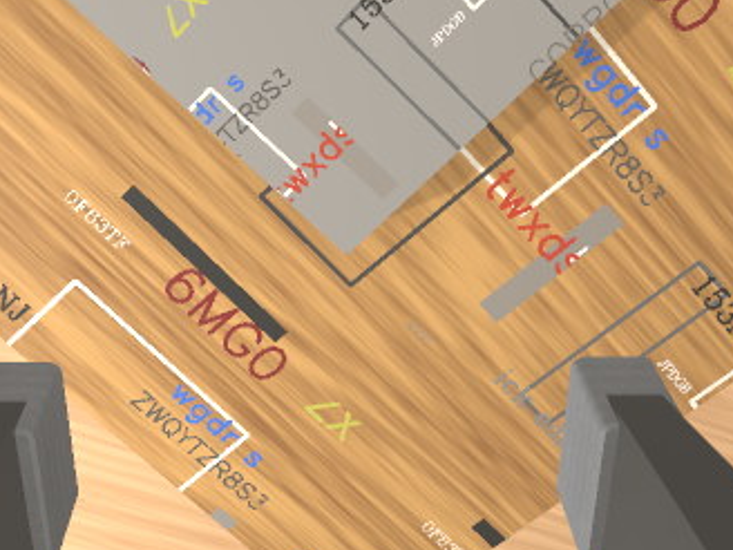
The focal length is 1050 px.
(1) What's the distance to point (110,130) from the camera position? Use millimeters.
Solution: Relative to the camera, point (110,130) sits at a depth of 378 mm.
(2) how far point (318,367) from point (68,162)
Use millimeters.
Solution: In the real scene, point (318,367) and point (68,162) are separated by 125 mm, point to point.
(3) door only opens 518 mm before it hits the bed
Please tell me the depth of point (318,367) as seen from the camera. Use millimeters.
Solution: The distance between the lens and point (318,367) is 419 mm.
